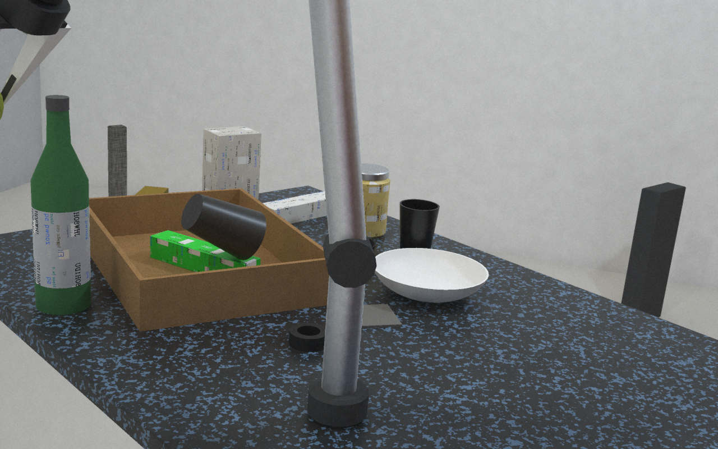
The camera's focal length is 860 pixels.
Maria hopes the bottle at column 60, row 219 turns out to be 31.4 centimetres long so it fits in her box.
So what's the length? 30.6 centimetres.
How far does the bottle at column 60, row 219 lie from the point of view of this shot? 116.2 centimetres.
